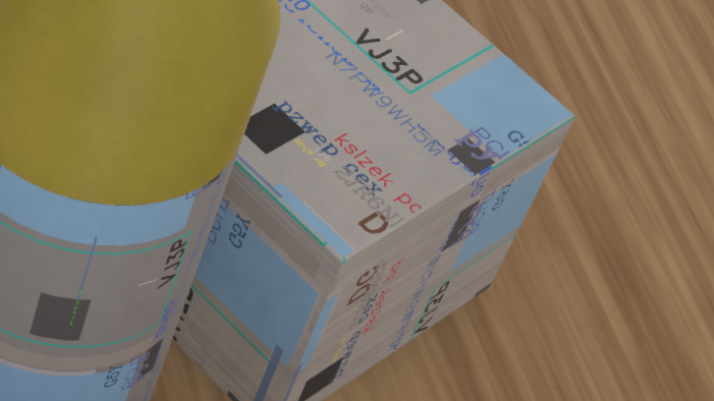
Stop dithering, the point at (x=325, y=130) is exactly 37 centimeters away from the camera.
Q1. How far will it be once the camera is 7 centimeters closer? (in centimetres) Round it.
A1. 30 centimeters

